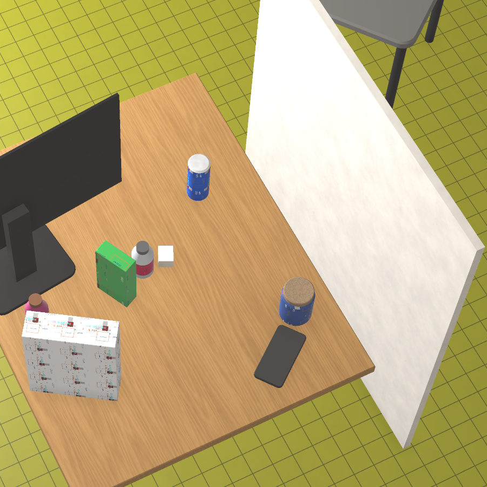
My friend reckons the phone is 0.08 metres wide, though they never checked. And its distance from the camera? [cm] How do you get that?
Real size ≈ 7.0 cm
Endpoints: (266, 349), (294, 363)
Apparent size = √((294 - 266)² + (363 - 349)²) = 31 px
Focal length ≈ 1580 px
Depth = focal length × real size / apparent size = 1580 × 7.0 / 31 = 356.8 cm
